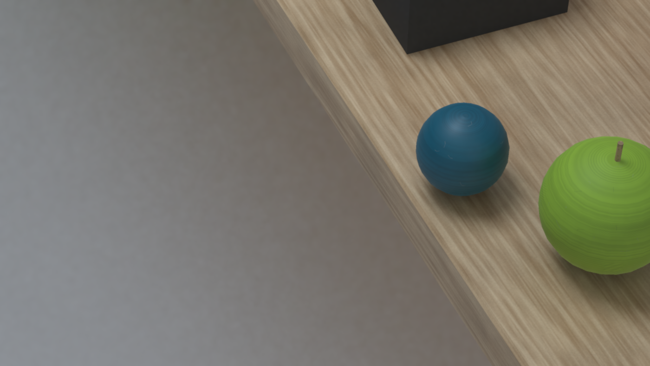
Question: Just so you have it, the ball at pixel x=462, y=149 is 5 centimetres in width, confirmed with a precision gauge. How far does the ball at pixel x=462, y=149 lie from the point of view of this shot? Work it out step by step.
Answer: True size = 5.0 cm (your figure)
Edges: (421, 128), (504, 169)
Size in the image = √((504 − 421)² + (169 − 128)²) = 93 px
Focal length ≈ 1650 px
Distance from the camera = focal length × true size / size in the image = 1650 × 5.0 / 93 = 88.7 cm
